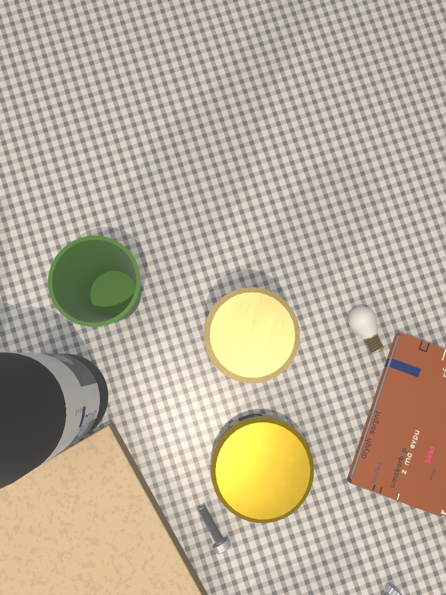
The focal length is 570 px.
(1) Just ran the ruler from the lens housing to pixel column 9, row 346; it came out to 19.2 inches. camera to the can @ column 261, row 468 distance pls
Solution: 17.7 inches from the camera.
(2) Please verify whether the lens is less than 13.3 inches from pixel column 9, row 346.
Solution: No.
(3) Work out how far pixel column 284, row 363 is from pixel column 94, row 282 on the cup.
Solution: It comes to 7.8 inches.
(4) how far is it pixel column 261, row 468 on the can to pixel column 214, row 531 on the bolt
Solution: Straight line: 2.8 inches.
